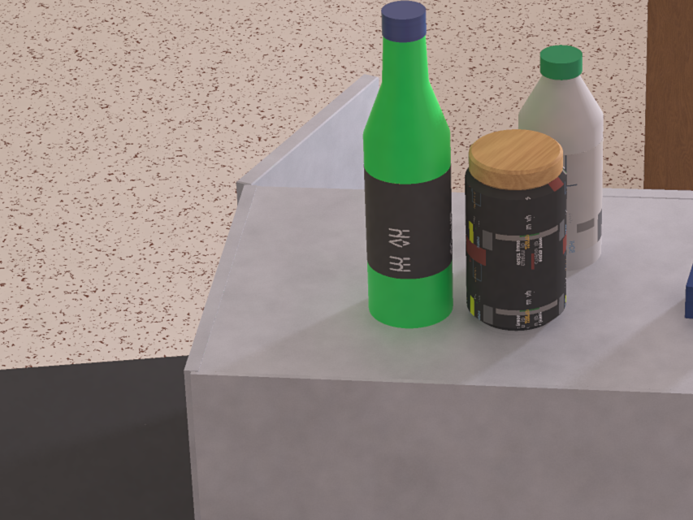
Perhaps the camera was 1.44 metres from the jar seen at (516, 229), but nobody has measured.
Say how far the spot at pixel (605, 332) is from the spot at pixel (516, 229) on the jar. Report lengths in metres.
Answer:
0.1 metres
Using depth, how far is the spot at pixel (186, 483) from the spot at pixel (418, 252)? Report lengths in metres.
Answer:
0.45 metres
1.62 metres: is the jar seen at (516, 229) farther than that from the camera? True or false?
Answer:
True
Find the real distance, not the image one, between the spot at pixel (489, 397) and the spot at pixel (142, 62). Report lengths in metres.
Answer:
2.99 metres
